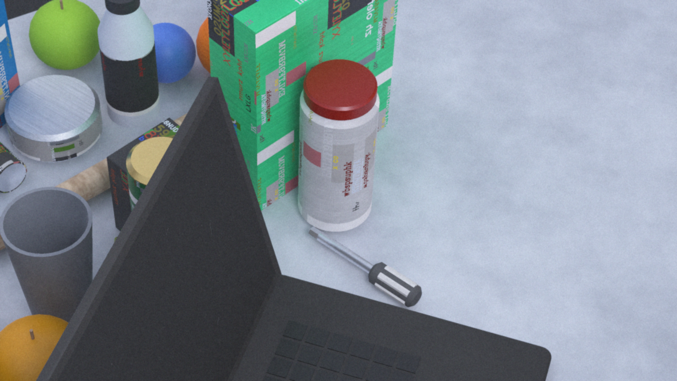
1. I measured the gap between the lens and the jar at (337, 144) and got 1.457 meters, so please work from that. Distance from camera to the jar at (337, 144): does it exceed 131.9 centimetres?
Yes.
